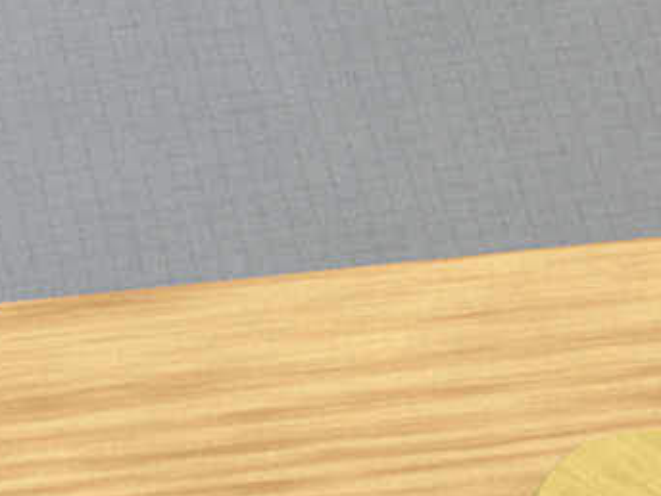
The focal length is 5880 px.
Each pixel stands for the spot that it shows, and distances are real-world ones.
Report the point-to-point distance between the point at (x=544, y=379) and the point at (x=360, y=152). approx. 12 cm
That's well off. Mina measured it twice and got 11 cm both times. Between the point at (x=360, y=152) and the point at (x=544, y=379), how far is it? 11 cm
